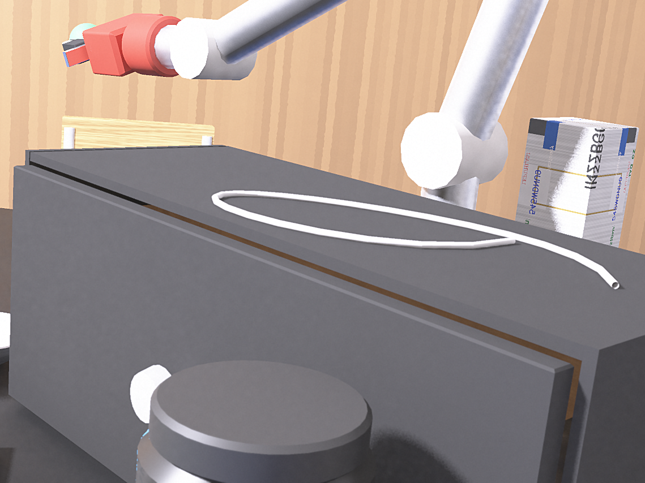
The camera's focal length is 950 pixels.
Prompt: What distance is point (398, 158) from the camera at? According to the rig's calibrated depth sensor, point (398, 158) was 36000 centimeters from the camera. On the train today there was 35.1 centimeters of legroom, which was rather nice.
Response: 36000 centimeters can't be right. It looks like about 386.6 centimeters.

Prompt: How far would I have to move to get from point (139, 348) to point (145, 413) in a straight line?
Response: Roughly 5.8 centimeters.

